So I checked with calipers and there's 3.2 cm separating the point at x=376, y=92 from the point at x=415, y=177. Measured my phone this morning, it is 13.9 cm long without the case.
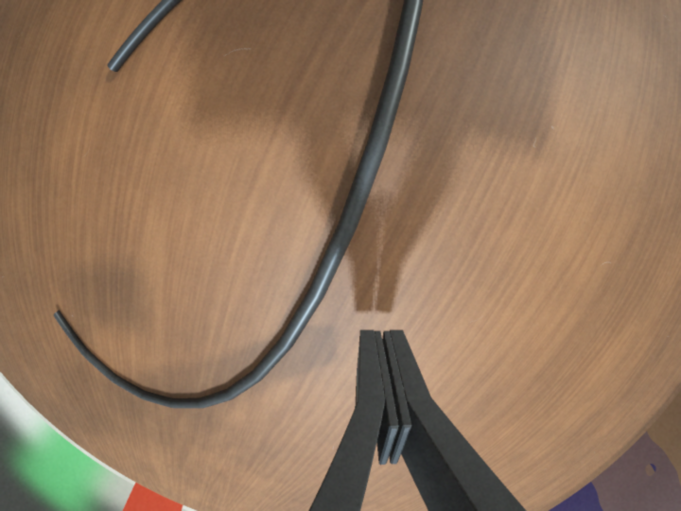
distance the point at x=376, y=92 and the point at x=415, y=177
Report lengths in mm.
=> 32 millimetres
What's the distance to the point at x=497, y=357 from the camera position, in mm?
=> around 121 millimetres
